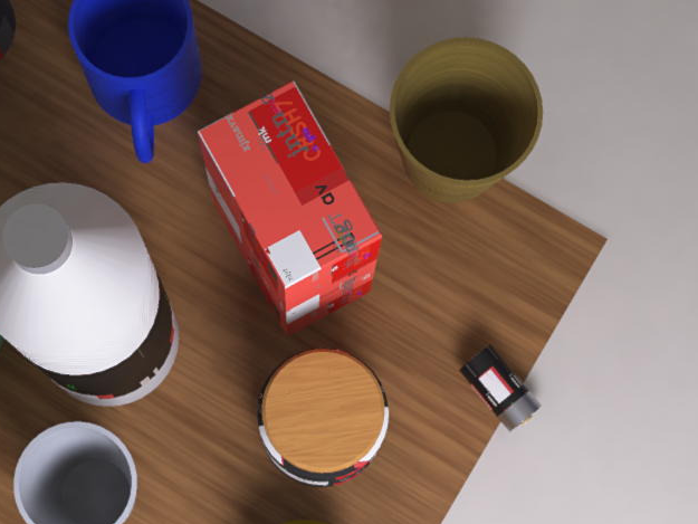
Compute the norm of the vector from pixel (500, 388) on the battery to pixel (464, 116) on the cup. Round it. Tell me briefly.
approx 18cm
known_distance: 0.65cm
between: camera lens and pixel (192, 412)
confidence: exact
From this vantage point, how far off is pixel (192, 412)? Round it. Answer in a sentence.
About 109cm, going by the photo. Is 0.65cm a typo?
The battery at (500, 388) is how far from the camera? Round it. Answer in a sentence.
It's 107cm away.
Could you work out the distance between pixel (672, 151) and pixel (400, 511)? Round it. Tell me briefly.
approx 29cm
